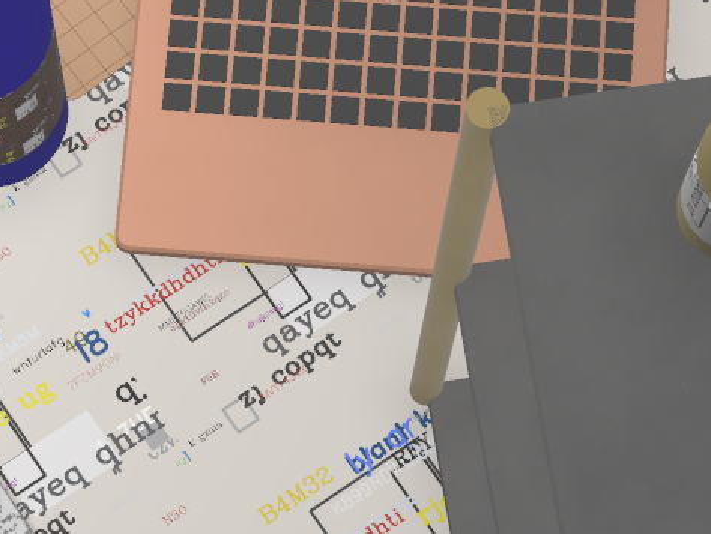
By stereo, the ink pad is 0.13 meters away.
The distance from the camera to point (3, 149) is 1.83 meters.
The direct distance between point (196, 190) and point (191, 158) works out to 0.02 meters.
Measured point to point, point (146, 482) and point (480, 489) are 0.18 meters apart.
